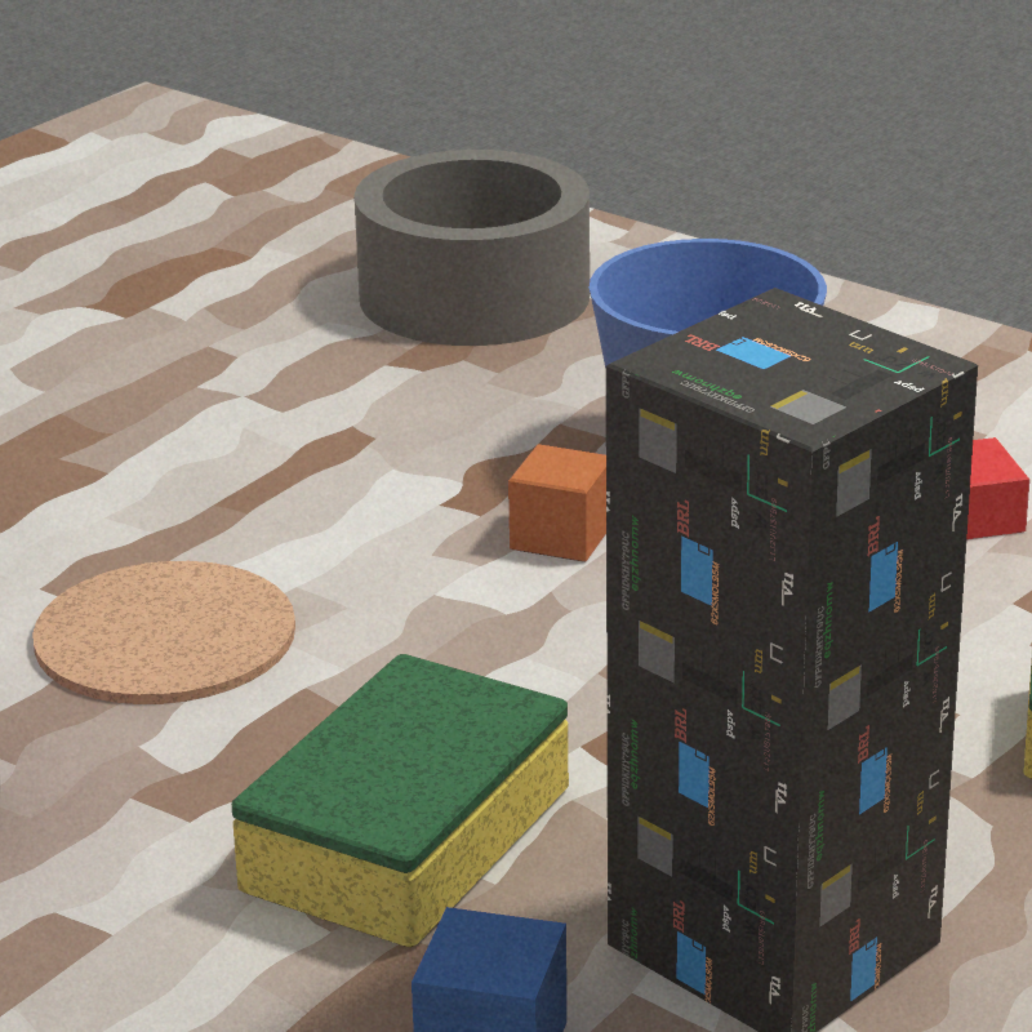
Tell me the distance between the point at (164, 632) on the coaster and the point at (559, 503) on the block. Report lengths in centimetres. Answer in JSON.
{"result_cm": 14.8}
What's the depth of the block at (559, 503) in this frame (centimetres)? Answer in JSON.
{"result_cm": 104.3}
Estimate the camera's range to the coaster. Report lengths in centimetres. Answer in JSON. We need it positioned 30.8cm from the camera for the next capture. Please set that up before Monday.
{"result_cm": 99.8}
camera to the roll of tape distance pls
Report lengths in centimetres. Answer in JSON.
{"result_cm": 119.2}
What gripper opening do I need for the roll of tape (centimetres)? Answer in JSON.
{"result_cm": 9.7}
